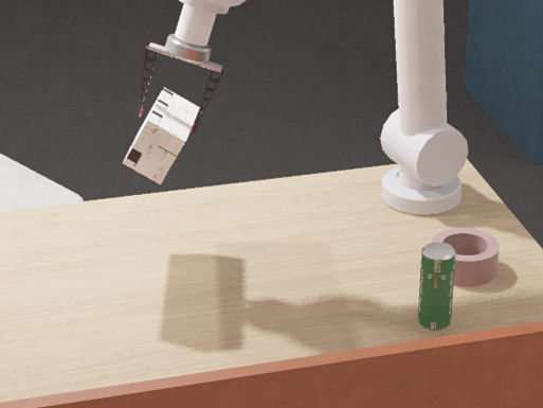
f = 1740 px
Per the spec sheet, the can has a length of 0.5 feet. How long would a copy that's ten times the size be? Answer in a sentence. Going by the figure you gave, it's 5 feet.
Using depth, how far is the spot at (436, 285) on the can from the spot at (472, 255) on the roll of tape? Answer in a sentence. It comes to 0.6 feet.
